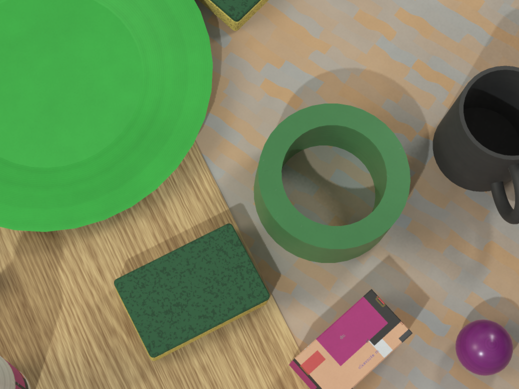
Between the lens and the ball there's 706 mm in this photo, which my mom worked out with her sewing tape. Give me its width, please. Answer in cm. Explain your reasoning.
Distance = 70.6 cm (as stated)
Edges: (455, 347), (512, 347)
Span in the image = 512 − 455 = 57 px
Focal length ≈ 1090 px
Actual span = distance × span in the image ÷ focal length = 70.6 × 57 ÷ 1090 = 3.7 cm
